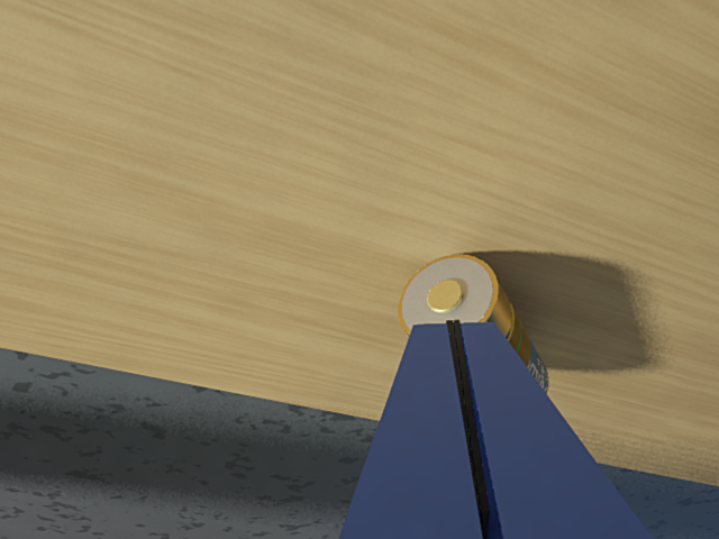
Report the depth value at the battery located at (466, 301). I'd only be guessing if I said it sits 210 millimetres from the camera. About 157 millimetres.
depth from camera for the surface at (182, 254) About 168 millimetres.
